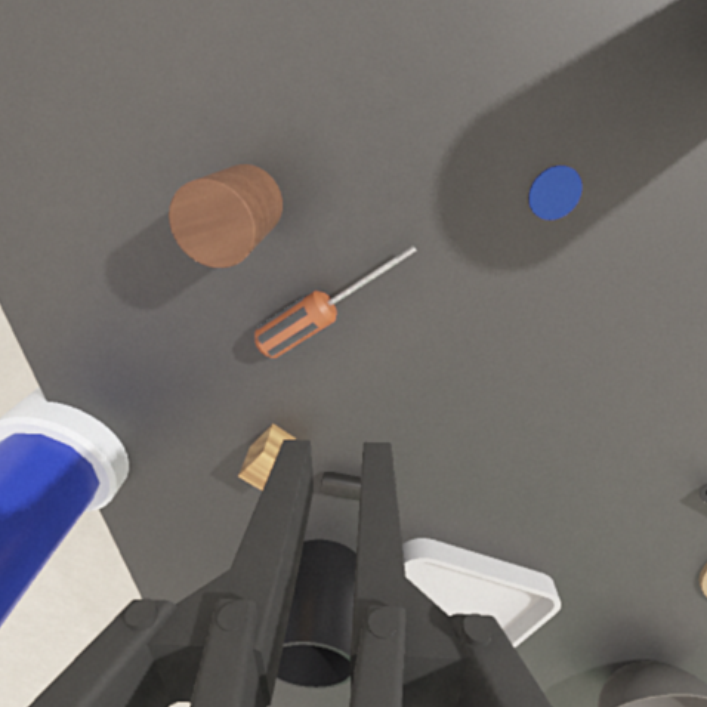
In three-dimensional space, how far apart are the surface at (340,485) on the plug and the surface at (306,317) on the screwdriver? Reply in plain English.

The straight-line distance between the surface at (340,485) on the plug and the surface at (306,317) on the screwdriver is 13.4 cm.

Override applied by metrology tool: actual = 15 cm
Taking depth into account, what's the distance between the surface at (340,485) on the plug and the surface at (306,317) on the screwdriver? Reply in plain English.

A straight line from the surface at (340,485) on the plug to the surface at (306,317) on the screwdriver would be 15 cm long.

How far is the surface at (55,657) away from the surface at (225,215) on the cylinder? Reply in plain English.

The vector from the surface at (225,215) on the cylinder to the surface at (55,657) has a length of 298.4 cm.

